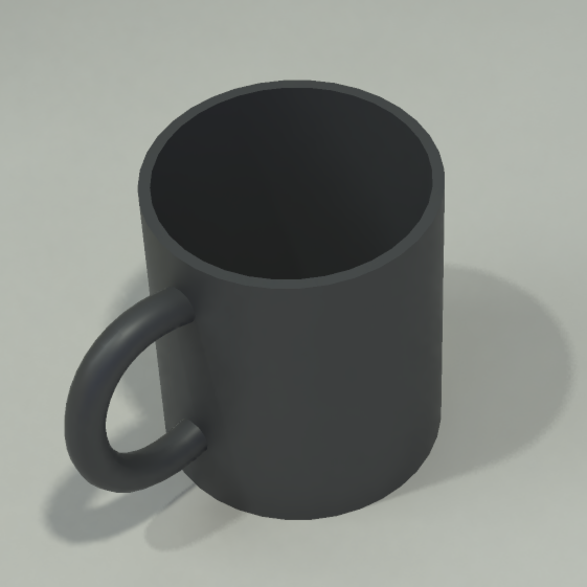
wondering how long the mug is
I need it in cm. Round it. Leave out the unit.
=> 11
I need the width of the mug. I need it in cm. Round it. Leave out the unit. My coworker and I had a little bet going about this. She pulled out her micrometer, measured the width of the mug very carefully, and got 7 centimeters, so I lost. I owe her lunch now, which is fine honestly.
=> 7
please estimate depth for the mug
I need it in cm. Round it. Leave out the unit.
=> 48
